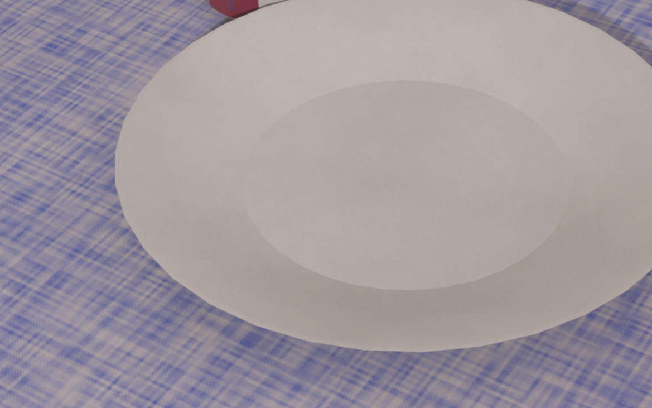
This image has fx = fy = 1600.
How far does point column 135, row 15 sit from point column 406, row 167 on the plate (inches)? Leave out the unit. 6.6
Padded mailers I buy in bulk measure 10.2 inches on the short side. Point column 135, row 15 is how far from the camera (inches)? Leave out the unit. 28.4
